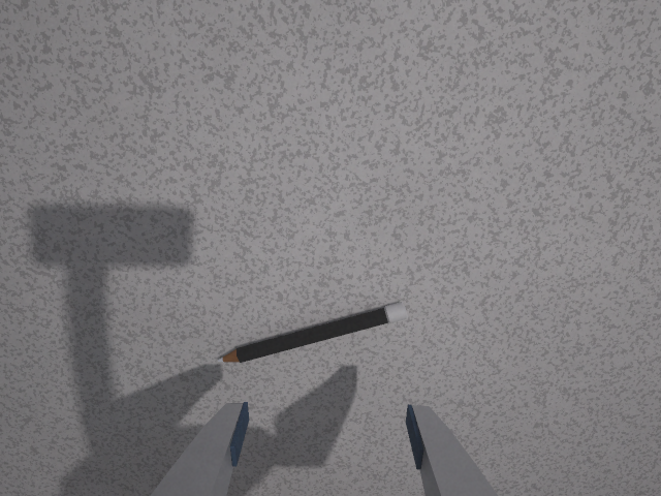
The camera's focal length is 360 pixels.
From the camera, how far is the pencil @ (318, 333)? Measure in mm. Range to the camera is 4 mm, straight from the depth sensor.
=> It looks closer to 205 mm, so I'd double-check that 4 mm.
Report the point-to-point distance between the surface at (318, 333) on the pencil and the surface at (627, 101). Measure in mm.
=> Roughly 193 mm.
